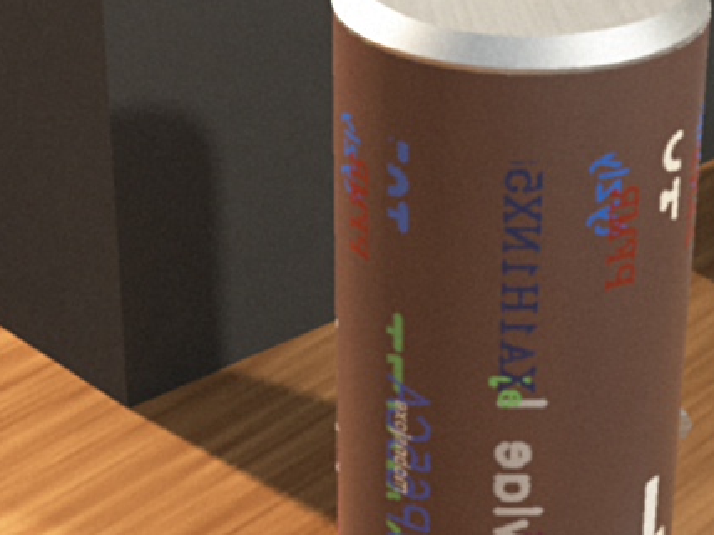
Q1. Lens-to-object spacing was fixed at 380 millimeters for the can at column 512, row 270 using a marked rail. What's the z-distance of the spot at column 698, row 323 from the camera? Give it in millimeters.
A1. 530 millimeters.

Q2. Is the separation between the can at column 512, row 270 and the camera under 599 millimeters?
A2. Yes.

